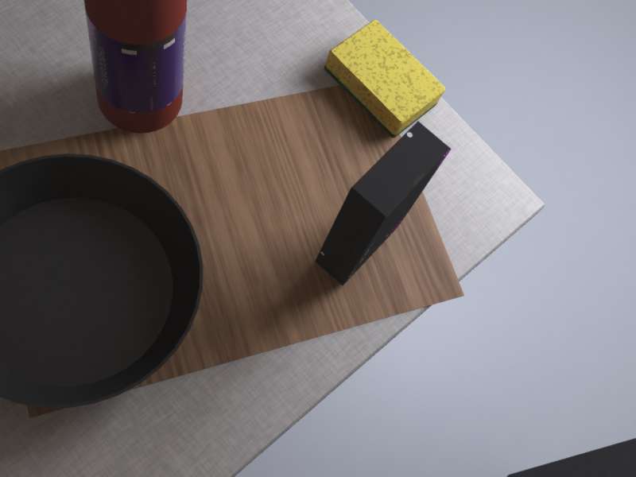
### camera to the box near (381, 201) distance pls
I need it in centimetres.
66.7 cm

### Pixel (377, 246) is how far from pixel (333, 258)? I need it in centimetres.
5 cm

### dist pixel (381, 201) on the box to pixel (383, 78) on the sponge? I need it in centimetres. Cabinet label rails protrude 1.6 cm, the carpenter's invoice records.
25.9 cm

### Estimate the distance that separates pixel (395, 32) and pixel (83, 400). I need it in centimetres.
127.2 cm

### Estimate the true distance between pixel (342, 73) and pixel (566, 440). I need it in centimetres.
91.4 cm

